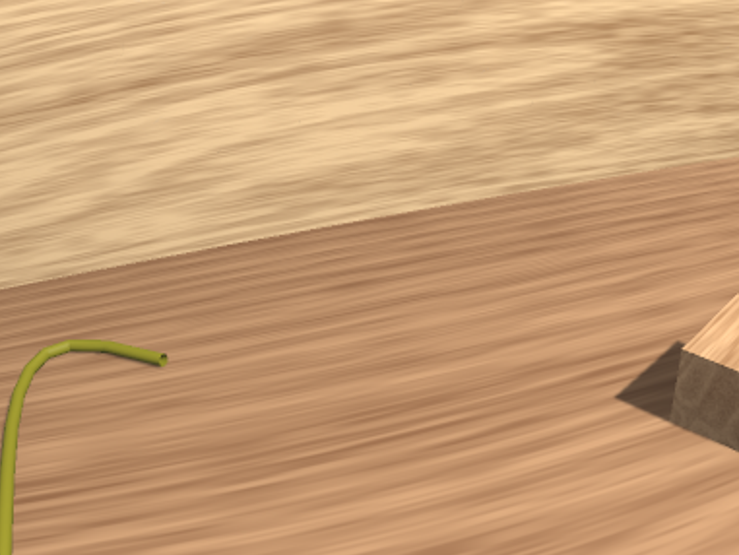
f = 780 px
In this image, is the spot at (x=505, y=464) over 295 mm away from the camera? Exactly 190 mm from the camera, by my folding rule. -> nope
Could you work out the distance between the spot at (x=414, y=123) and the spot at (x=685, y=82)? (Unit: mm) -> 276 mm
